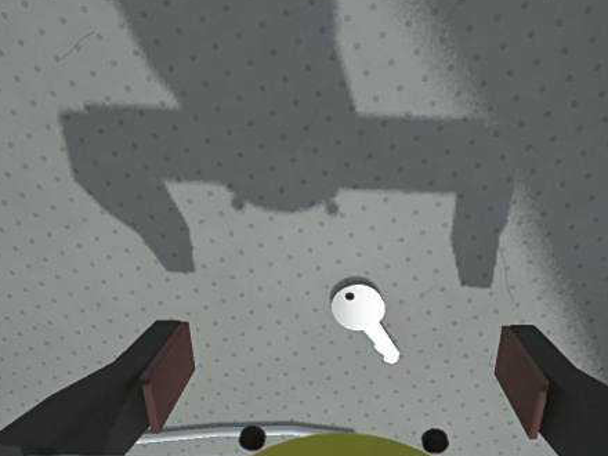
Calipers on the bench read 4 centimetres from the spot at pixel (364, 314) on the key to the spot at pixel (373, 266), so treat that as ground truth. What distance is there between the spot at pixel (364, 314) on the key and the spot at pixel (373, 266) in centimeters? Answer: It comes to 4 centimeters.
